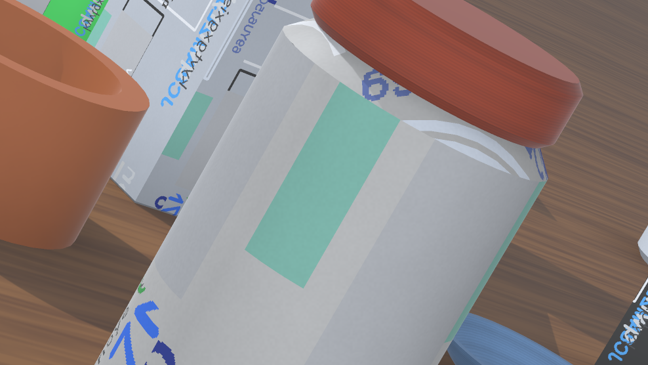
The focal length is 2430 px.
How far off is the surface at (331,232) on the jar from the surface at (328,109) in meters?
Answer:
That's roughly 0.023 m.
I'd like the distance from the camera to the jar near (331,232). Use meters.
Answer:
Approximately 0.465 m.
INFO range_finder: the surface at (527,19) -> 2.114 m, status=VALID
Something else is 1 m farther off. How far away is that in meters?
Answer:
It works out to 3.114 m.
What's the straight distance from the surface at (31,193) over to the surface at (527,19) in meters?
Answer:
1.442 m
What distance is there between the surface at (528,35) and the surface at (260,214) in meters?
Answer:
Straight line: 1.538 m.
